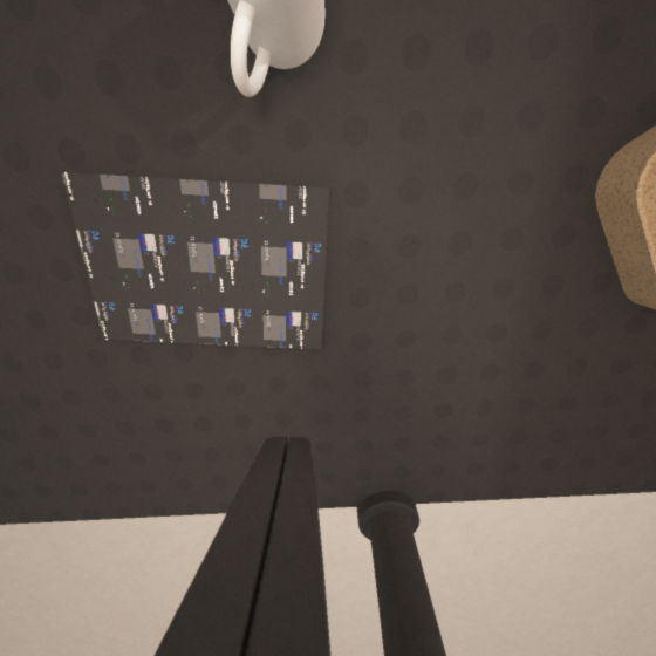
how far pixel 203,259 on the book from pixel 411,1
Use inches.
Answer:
10.7
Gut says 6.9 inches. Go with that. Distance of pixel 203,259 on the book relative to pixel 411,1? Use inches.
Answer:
10.7
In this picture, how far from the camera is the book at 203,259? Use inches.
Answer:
11.3
